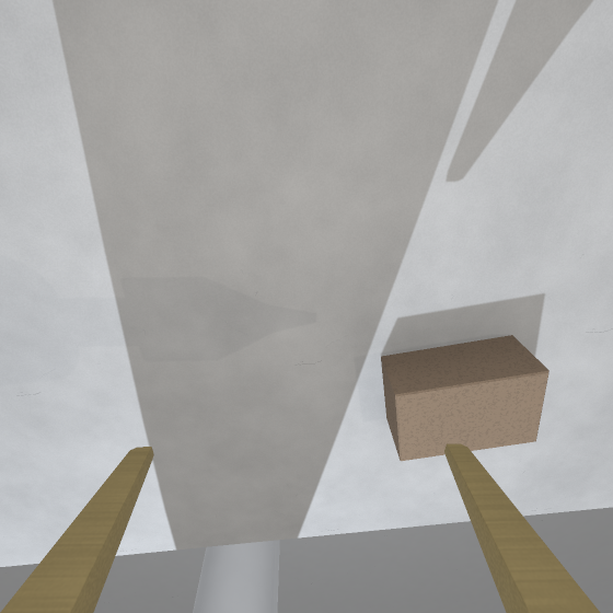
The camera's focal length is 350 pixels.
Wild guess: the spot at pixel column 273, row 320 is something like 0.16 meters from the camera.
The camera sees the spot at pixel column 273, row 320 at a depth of 0.19 meters.
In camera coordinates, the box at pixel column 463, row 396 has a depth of 0.18 meters.
